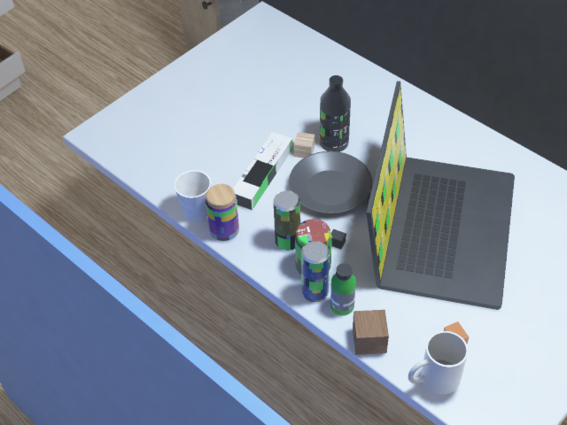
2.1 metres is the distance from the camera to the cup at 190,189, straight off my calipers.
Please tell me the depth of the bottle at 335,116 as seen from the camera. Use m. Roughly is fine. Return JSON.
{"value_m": 2.1}
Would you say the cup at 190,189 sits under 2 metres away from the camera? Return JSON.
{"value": false}
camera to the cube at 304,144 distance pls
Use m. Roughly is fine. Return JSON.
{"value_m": 2.2}
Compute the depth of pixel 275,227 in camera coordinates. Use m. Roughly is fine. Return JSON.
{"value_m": 2}
